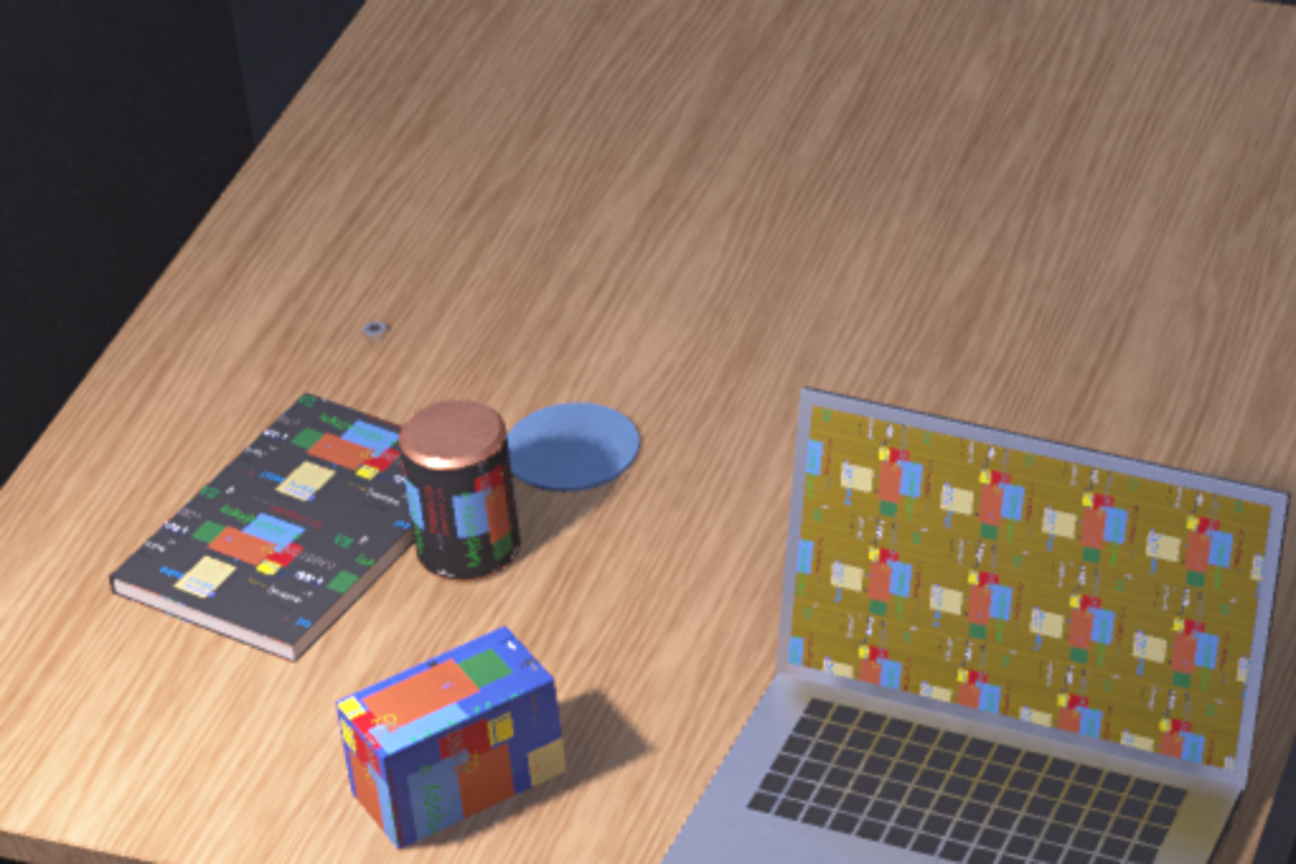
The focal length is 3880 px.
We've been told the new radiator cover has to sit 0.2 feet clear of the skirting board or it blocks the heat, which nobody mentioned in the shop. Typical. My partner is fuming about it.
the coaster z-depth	9.2 feet
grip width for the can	0.2 feet
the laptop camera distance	8.4 feet
